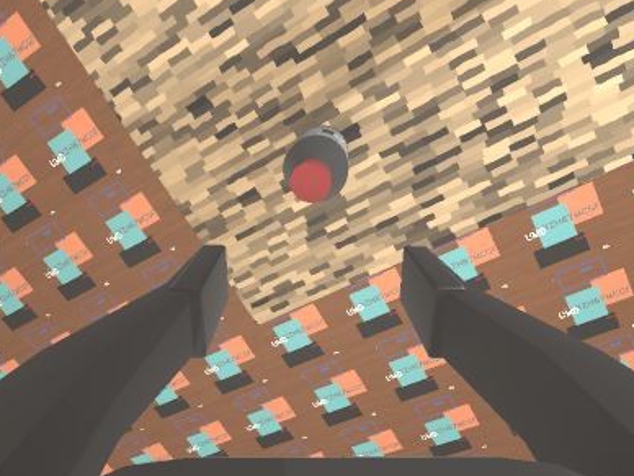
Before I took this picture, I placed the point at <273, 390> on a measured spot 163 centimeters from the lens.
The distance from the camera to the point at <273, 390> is 163 centimeters.
